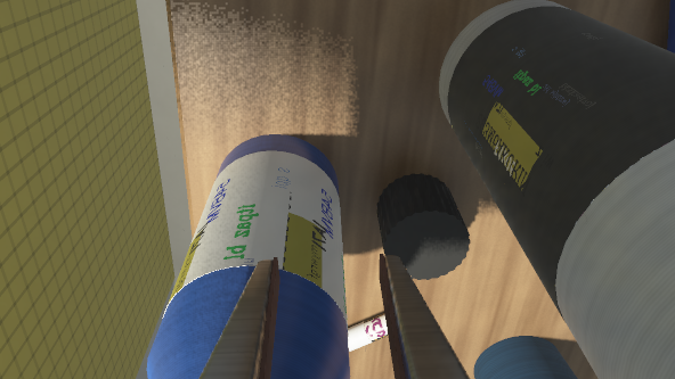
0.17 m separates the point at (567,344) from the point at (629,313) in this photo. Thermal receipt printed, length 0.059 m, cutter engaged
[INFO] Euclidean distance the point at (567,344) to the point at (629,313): 0.17 m.
